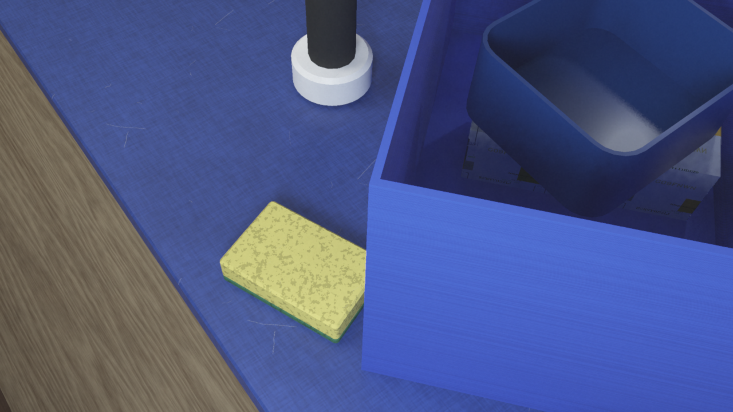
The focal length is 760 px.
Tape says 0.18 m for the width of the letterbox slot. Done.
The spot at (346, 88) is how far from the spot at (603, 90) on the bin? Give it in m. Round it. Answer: 0.22 m.
